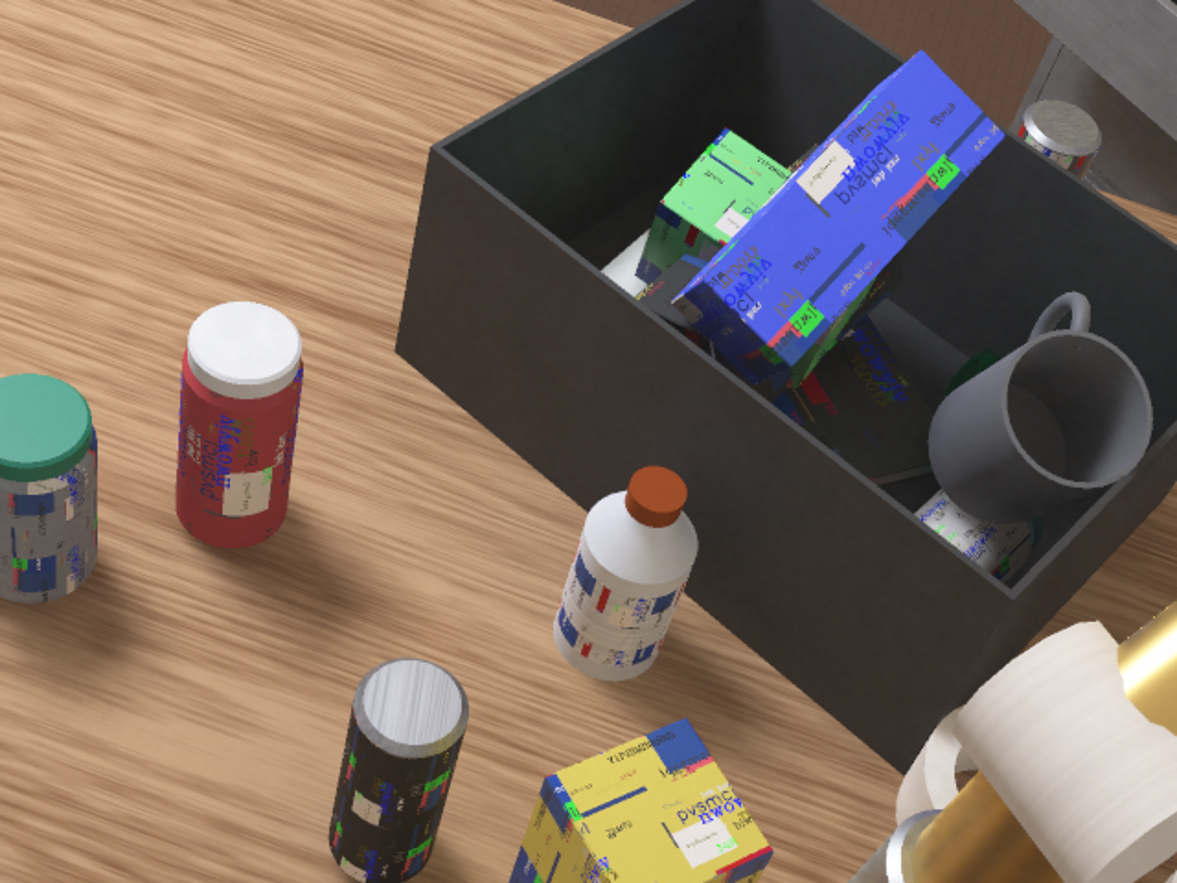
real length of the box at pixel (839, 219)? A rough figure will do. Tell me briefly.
I'd put the box at pixel (839, 219) at 19 cm.

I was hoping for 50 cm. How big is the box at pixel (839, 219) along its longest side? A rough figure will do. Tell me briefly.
It comes to about 19 cm.

